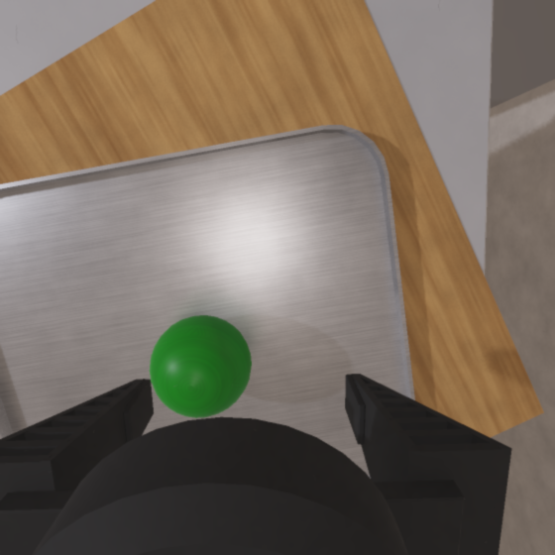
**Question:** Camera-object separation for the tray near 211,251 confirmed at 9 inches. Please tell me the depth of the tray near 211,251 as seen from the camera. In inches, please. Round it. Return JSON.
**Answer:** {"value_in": 9}

